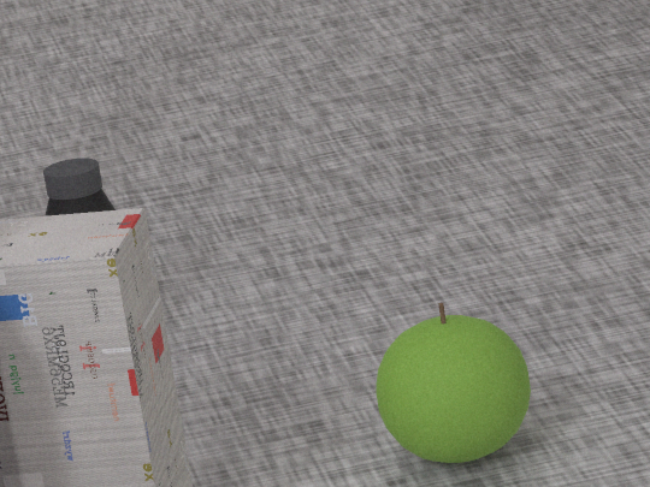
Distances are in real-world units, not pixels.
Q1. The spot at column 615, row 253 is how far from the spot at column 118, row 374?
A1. Roughly 0.46 m in a straight line.

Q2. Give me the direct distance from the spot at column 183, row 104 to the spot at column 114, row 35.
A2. Estimated: 0.2 m.

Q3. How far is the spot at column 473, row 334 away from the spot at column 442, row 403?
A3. Around 0.04 m, point to point.

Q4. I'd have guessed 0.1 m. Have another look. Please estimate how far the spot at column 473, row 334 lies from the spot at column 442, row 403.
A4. Close to 0.04 m.

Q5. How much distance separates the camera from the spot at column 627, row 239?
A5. It's 2.03 m away.

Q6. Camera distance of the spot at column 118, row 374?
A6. That's 1.63 m.

